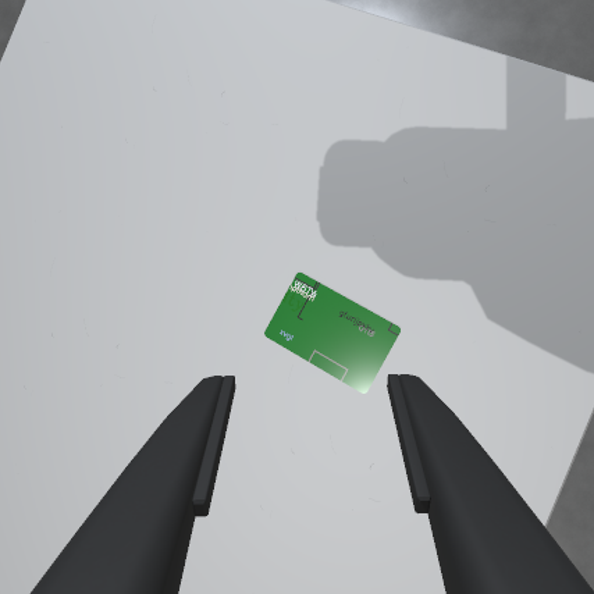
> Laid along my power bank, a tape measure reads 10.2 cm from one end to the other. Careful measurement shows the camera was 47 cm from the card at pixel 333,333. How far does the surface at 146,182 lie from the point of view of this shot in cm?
51.7 centimeters
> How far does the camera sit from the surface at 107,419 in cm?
51.6 centimeters
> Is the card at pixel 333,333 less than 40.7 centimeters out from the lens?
no
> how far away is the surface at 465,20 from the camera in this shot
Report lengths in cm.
135.2 centimeters
